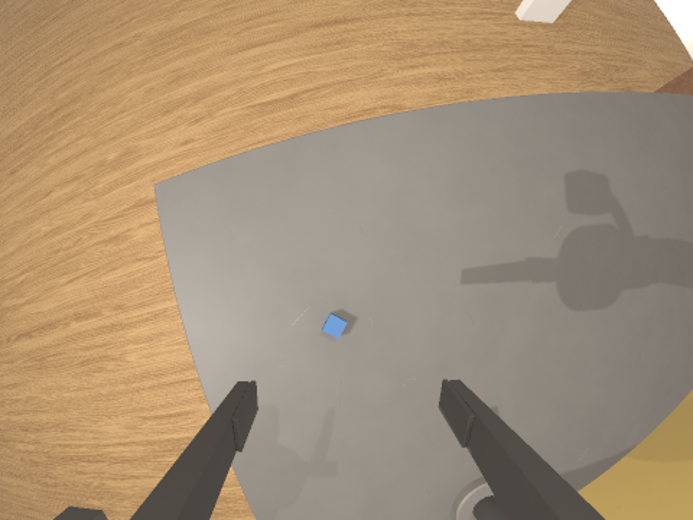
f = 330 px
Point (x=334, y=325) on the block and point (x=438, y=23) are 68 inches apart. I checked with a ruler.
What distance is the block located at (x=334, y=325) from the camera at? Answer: 13.9 inches
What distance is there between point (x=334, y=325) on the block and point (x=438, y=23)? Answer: 68 inches
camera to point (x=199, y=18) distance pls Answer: 50.8 inches
